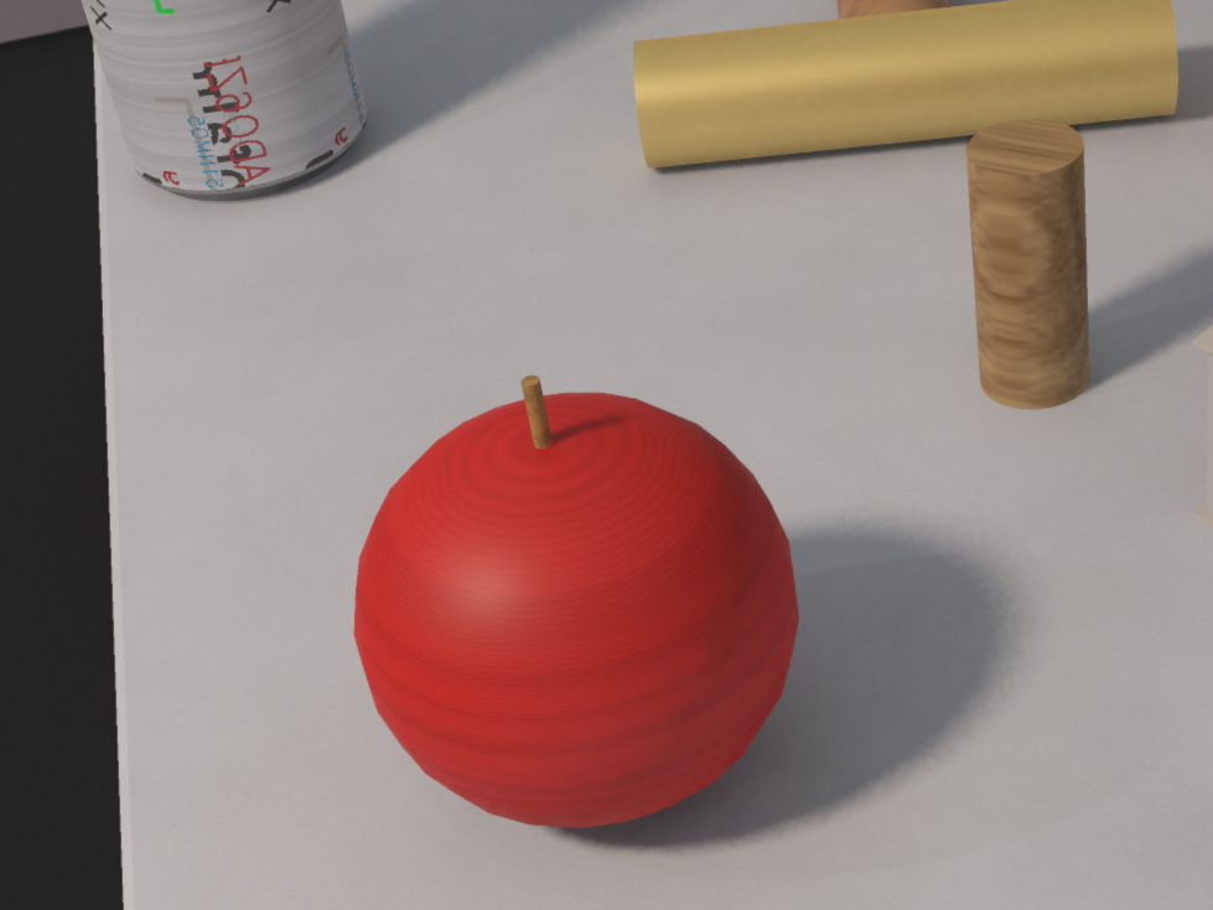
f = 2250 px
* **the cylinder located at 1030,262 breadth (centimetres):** 1.9
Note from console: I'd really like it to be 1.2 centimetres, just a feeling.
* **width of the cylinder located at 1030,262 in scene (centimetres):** 1.9
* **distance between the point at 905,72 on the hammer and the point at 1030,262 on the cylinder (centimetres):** 9.6
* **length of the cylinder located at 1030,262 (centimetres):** 5
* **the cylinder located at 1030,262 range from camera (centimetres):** 37.6
